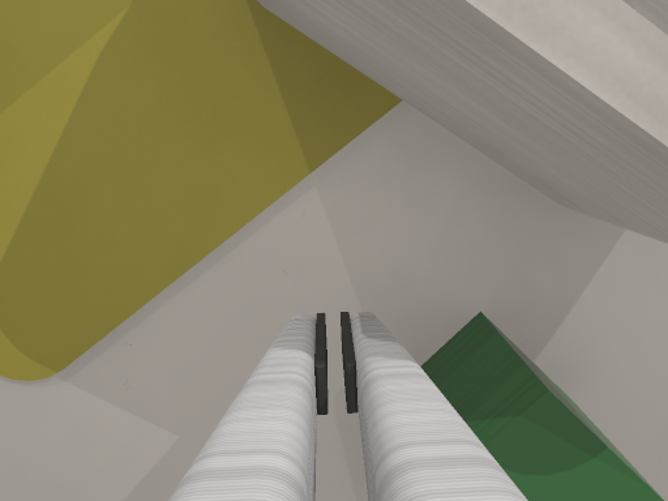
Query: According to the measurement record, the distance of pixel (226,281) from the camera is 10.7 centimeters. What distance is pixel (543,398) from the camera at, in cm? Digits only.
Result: 7.9
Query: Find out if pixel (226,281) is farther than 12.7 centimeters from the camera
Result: no
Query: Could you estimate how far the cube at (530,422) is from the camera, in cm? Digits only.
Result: 8
